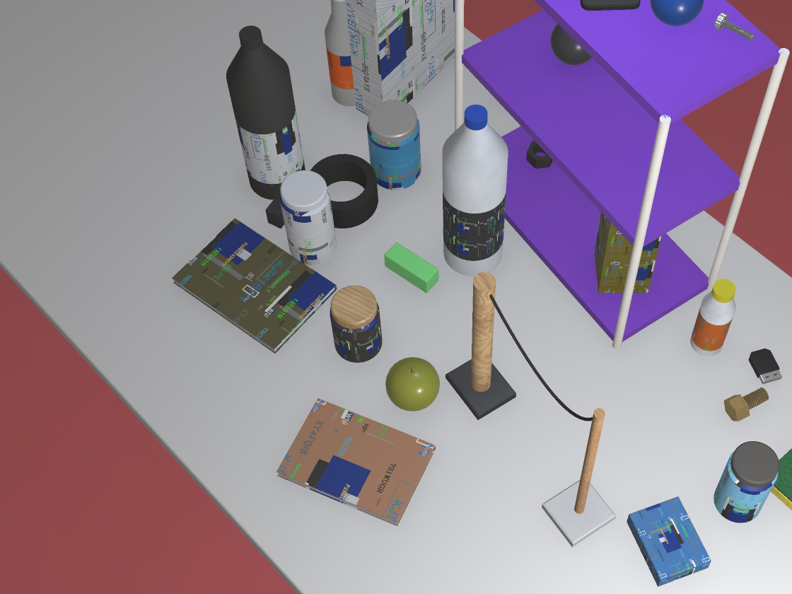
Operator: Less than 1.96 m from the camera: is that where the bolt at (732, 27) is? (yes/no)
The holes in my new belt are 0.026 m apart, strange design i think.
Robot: Yes.
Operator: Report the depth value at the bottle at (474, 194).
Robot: Maybe 1.69 m.
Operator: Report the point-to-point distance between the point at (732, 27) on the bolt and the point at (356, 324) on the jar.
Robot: Looks like 0.62 m.
